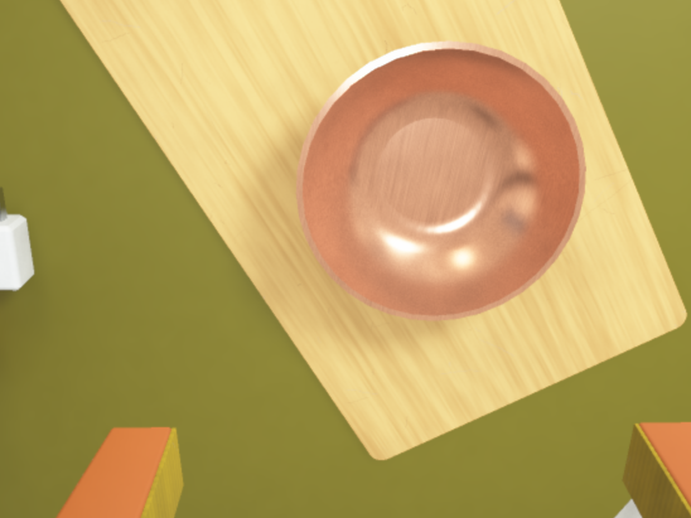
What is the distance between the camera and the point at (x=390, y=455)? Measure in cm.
44
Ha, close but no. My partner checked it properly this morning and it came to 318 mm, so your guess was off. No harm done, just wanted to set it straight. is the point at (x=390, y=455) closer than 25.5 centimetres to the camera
No.
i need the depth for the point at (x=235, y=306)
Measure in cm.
29
